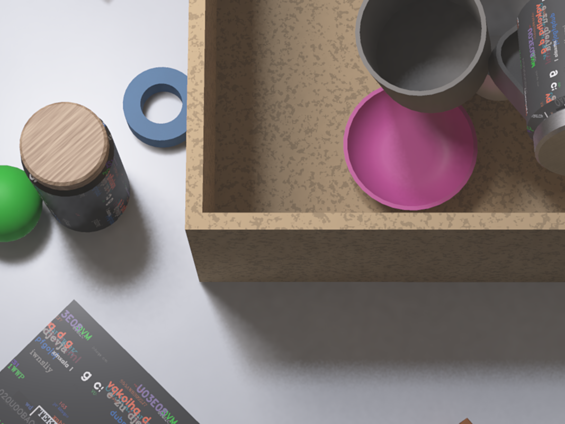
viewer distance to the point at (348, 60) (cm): 105.2
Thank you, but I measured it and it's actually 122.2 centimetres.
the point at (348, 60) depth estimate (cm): 122.2
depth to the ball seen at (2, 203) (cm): 112.5
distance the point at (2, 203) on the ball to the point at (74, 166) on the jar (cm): 11.4
